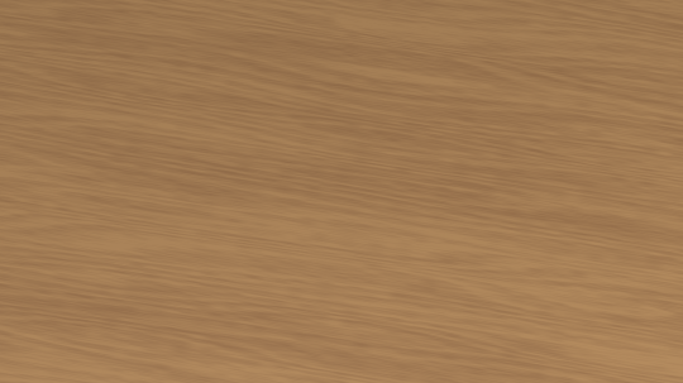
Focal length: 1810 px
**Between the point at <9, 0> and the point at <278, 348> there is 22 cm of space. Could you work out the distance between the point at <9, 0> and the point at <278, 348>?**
I get 22 cm.

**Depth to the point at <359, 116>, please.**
It's 86 cm away.

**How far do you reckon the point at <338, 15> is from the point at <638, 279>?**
I get 19.1 cm.

